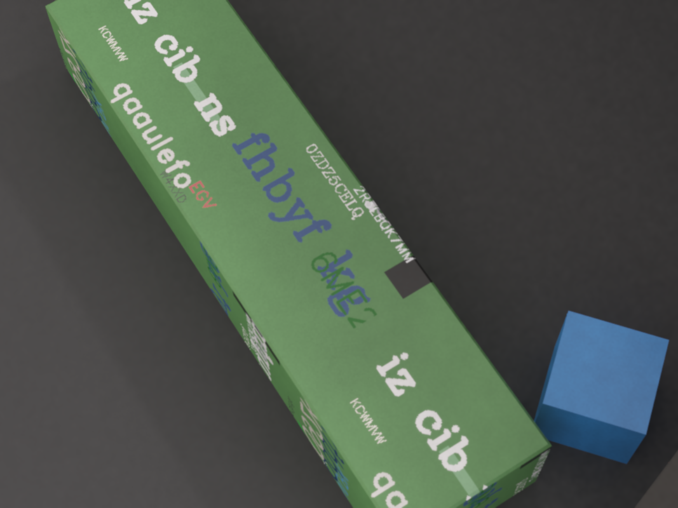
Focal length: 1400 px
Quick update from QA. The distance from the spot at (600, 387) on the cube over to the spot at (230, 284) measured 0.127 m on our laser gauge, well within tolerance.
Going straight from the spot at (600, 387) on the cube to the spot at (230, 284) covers 0.127 m.
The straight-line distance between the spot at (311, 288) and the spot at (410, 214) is 0.075 m.
